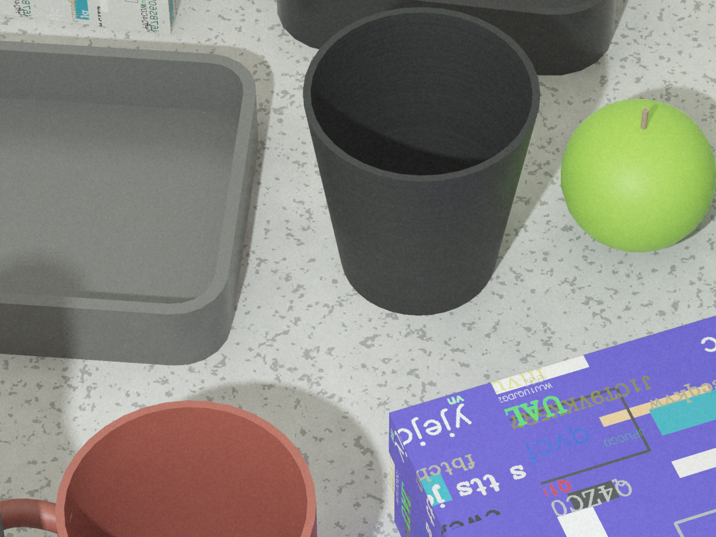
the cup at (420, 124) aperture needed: 86 millimeters
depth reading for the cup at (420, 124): 1144 millimeters
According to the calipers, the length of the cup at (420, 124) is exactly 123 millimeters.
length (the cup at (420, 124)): 123 millimeters
